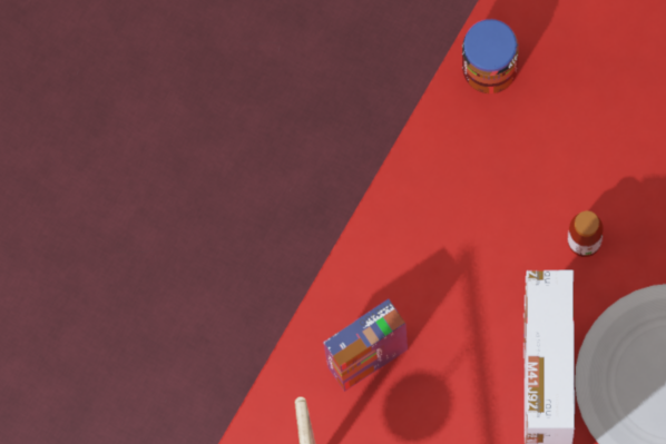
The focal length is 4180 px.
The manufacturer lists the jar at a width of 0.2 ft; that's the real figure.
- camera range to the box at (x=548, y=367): 14.6 ft.
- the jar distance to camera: 15.3 ft.
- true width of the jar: 0.2 ft.
